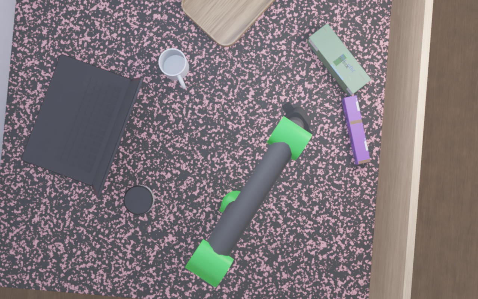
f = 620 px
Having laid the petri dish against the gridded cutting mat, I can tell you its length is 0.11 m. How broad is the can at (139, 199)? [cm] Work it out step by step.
Distance from the camera ~ 177.2 cm
Endpoints: (123, 199), (154, 199)
Size in the image = 154 - 123 = 31 px
Actual size = distance from the camera * size in the image / focal length = 177.2 * 31 / 620 = 8.9 cm
